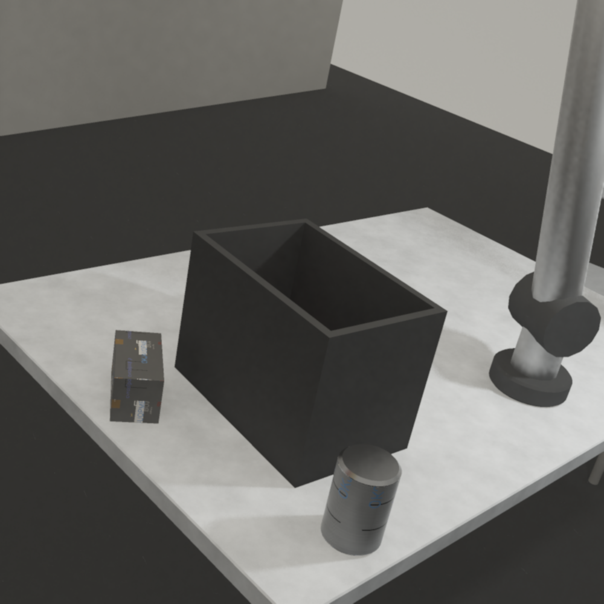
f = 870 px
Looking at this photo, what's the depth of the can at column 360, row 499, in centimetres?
The distance from the camera to the can at column 360, row 499 is 95.9 cm.
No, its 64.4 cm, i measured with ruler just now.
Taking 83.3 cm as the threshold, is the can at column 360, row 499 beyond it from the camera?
no
